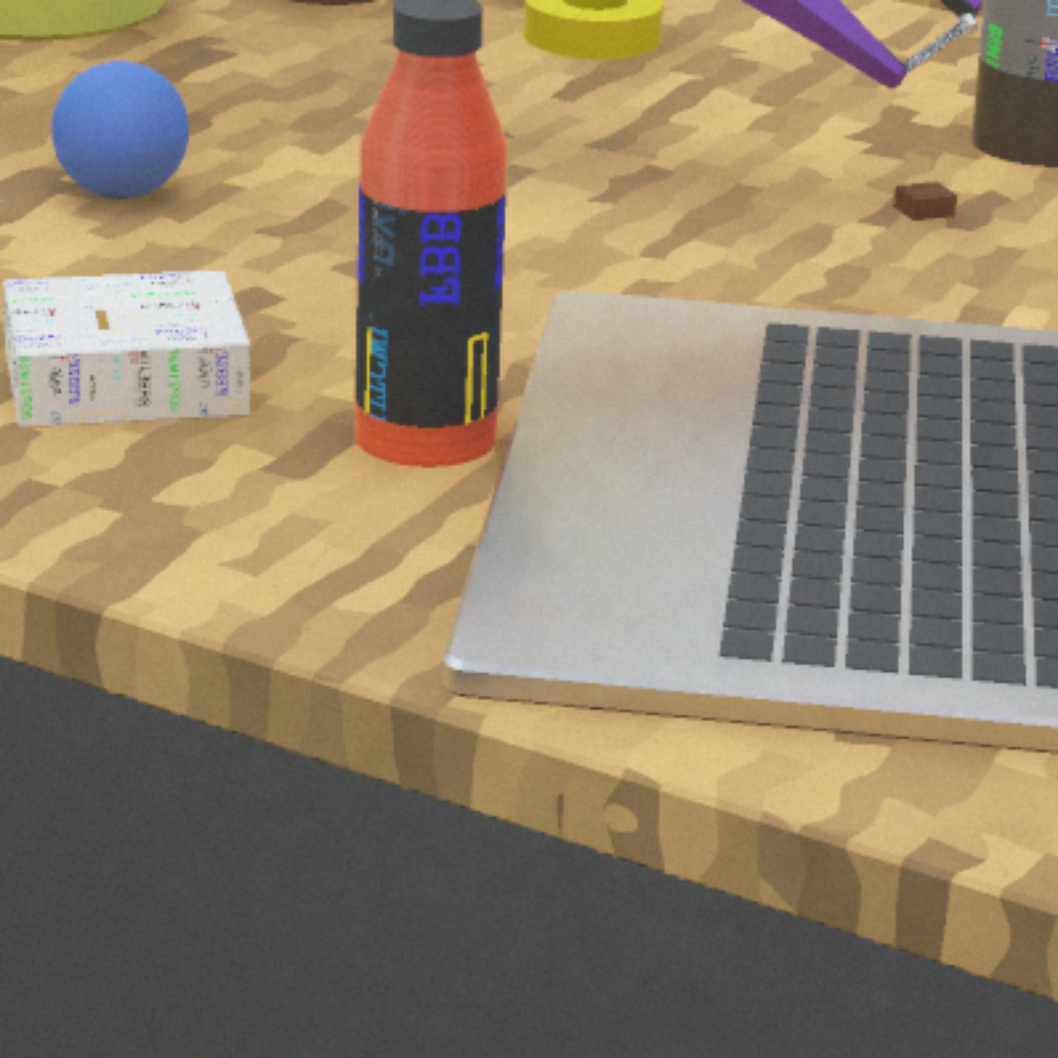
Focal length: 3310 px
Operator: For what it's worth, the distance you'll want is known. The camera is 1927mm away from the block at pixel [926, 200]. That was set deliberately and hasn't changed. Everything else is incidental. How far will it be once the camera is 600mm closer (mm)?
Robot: 1327mm.
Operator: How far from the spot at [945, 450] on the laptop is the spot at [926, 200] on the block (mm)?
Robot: 361mm.
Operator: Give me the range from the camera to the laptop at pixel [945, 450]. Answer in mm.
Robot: 1591mm.
